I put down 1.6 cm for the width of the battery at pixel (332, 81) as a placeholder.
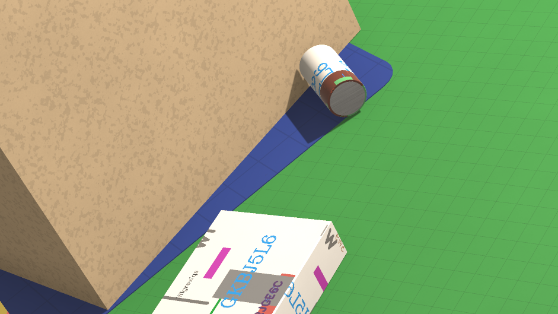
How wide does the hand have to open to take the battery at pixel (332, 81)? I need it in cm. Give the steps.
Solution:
Depth: about 107.2 cm
Opposite edges: (316, 94), (348, 67)
Apparent span = sqrt((348 - 316)^2 + (94 - 67)^2) = 42 px
Focal length: about 1730 px
Physical span = depth * apparent span / focal length = 107.2 * 42 / 1730 = 2.6 cm
